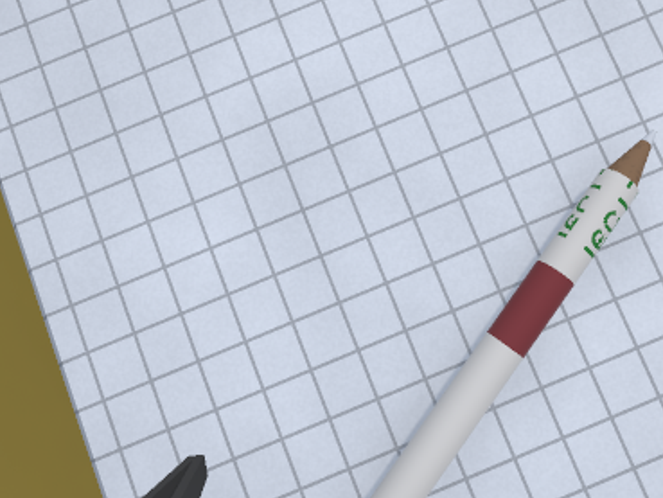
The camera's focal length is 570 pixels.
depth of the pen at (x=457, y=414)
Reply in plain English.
Relative to the camera, the pen at (x=457, y=414) sits at a depth of 99 mm.

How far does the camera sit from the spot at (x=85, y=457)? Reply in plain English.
The distance between the lens and the spot at (x=85, y=457) is 260 mm.

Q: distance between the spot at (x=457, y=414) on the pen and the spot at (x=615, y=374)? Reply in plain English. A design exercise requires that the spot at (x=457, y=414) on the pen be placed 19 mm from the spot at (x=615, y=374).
Straight-line distance, the spot at (x=457, y=414) on the pen to the spot at (x=615, y=374): 32 mm.

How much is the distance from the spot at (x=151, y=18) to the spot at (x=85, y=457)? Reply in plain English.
From the spot at (x=151, y=18) to the spot at (x=85, y=457) it is 203 mm.

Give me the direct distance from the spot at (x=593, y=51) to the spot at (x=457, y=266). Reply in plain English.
The vector from the spot at (x=593, y=51) to the spot at (x=457, y=266) has a length of 52 mm.

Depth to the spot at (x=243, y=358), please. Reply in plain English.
The spot at (x=243, y=358) sits 115 mm from the camera.

